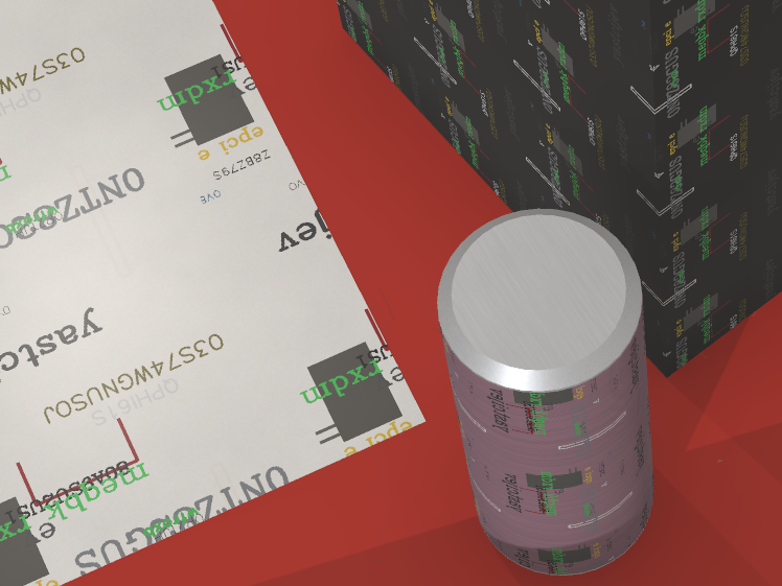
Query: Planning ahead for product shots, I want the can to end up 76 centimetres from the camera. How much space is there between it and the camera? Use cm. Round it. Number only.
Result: 77
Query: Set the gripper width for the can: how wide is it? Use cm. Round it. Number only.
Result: 5
